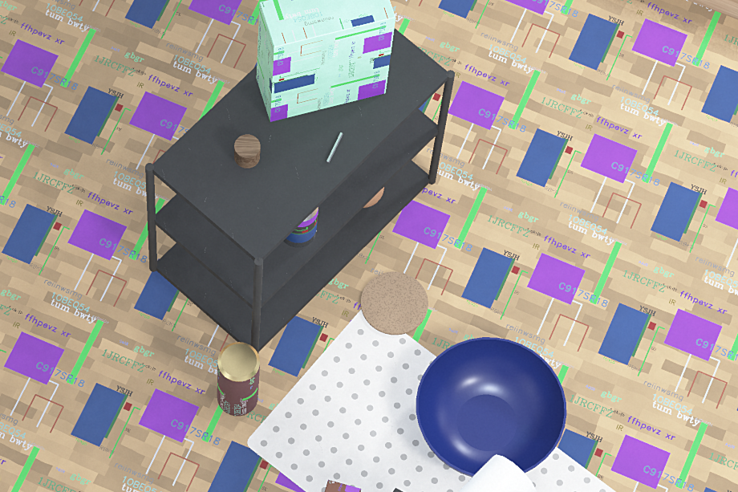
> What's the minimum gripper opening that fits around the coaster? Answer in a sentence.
I'd say 0.09 m.
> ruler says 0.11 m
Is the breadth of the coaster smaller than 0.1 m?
No.
